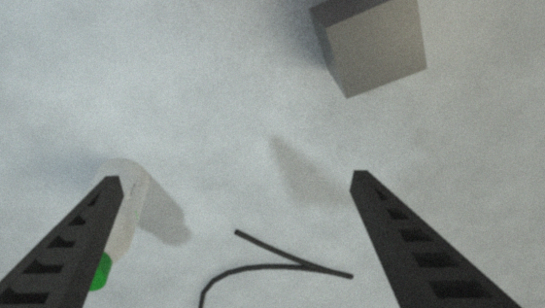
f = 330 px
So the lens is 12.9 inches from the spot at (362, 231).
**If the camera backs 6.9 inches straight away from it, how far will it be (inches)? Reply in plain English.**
That comes to 19.8 inches.

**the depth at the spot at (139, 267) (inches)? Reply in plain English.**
13 inches.

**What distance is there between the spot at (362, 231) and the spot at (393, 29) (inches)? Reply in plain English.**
I get 8.1 inches.

